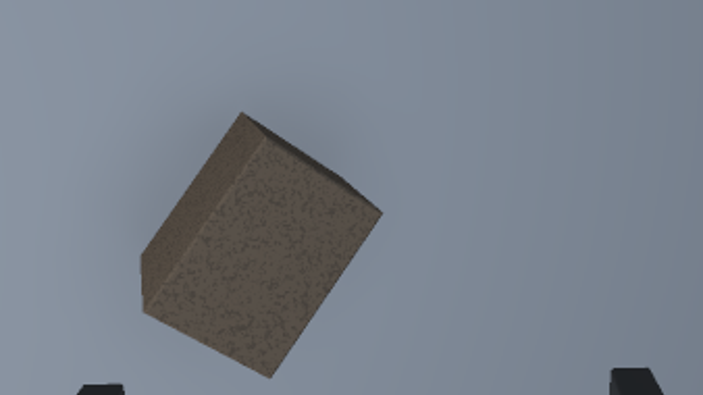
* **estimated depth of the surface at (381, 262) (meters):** 0.34
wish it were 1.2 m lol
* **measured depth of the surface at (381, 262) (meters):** 0.34
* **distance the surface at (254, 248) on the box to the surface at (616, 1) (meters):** 0.18
